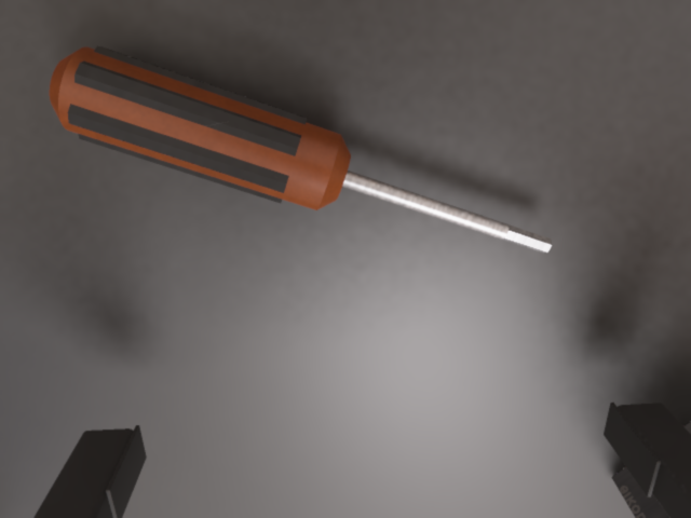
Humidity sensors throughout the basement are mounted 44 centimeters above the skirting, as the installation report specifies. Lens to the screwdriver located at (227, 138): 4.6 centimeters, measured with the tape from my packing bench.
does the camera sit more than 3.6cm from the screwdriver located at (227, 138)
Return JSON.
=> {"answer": true}
